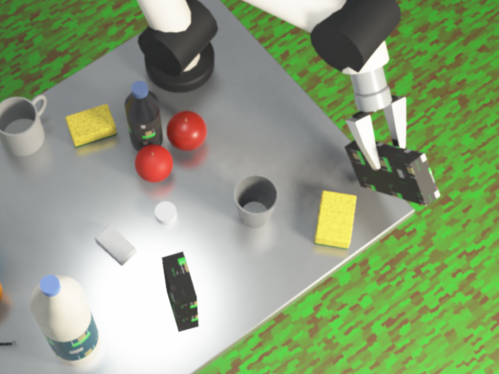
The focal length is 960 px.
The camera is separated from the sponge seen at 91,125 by 6.2 feet.
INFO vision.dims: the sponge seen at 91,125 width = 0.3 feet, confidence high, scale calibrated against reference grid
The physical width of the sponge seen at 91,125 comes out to 0.3 feet.
